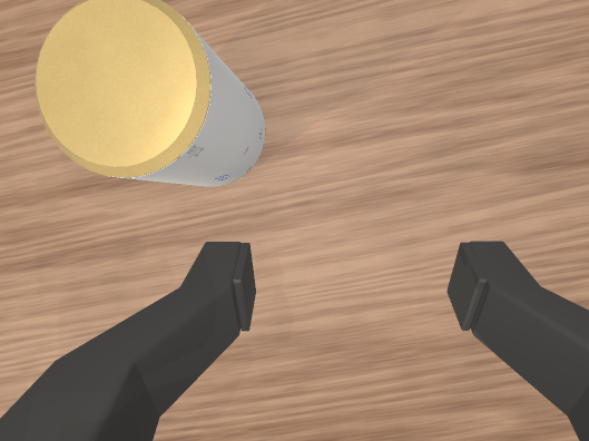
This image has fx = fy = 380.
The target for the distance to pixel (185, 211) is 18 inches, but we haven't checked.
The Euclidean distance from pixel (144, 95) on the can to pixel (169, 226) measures 5 inches.
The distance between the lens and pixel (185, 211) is 11 inches.
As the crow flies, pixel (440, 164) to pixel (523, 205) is 2 inches.
